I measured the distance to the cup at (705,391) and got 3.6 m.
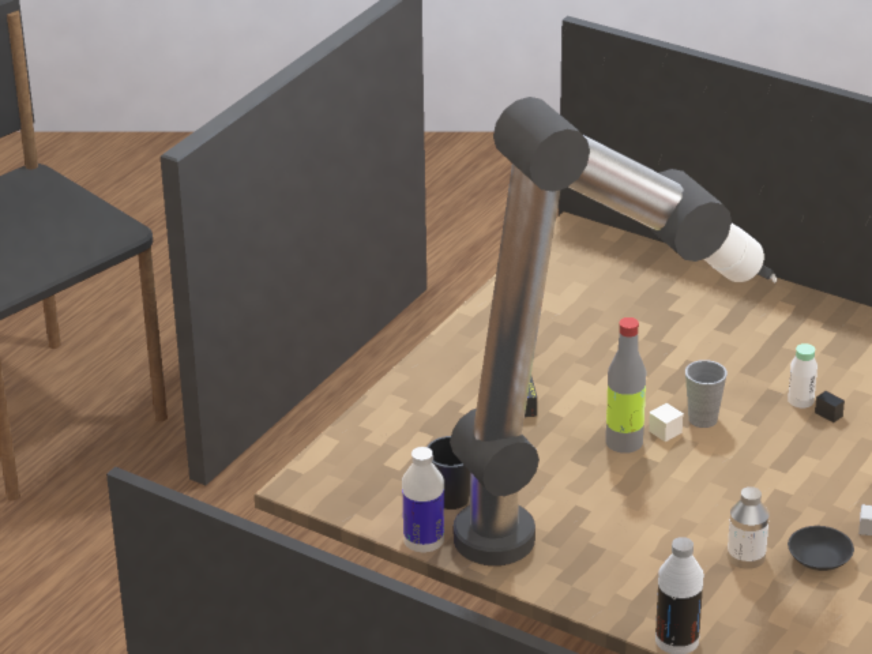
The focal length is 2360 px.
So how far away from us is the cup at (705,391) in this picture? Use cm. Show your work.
Distance from the camera = 360.0 cm (your figure)
No estimate is needed, so the answer is 360.0 cm.
